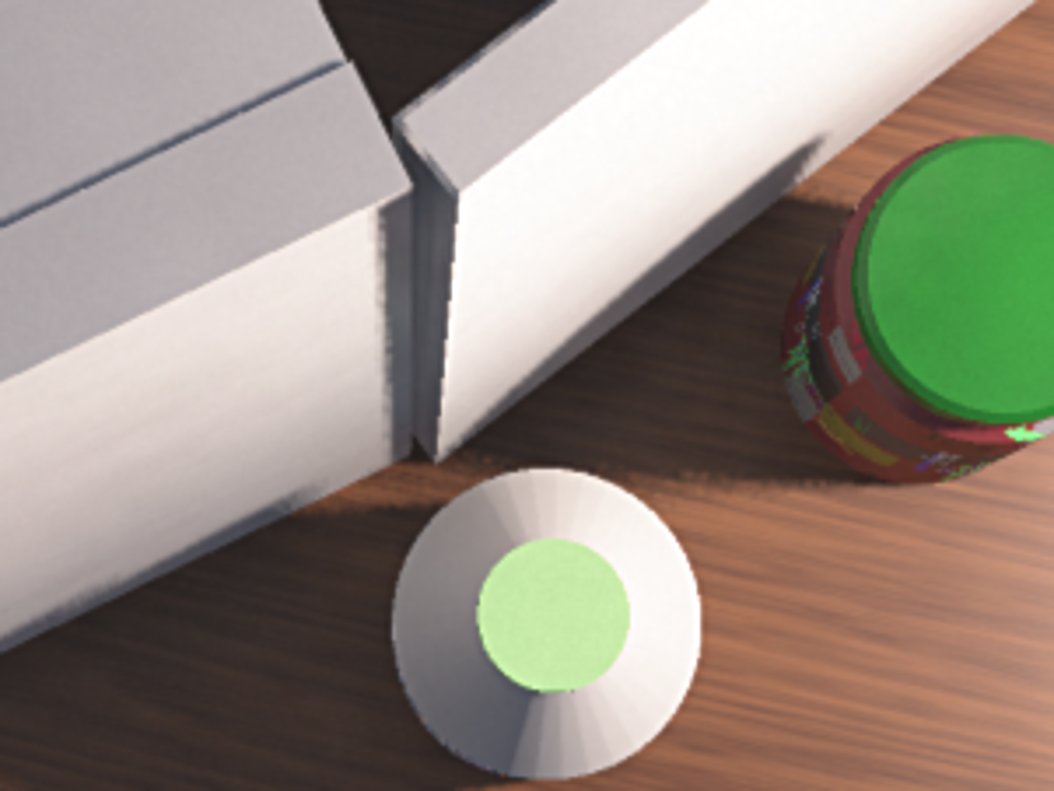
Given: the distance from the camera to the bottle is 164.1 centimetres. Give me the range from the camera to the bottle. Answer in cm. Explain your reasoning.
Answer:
Depth = 164.1 cm (given)
So the depth is 164.1 cm.
